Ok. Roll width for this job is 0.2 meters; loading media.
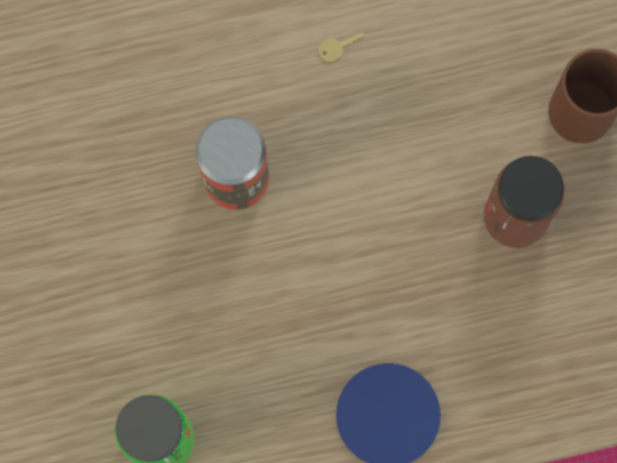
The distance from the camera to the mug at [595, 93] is 1.8 meters.
